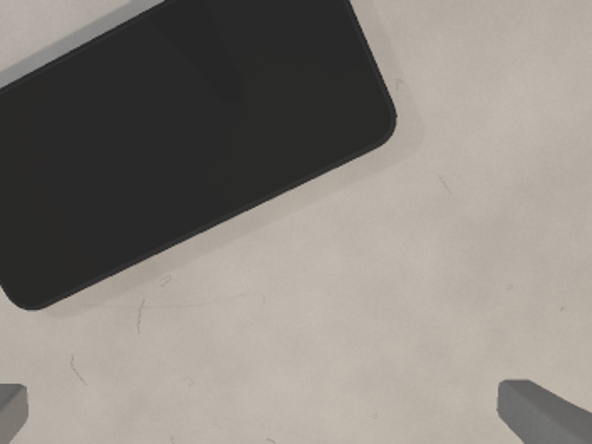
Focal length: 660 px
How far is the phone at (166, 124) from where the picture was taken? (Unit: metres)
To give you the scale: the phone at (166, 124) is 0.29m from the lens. 0.29m.
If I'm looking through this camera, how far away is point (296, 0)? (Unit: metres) 0.285m.
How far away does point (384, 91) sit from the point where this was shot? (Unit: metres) 0.292m.
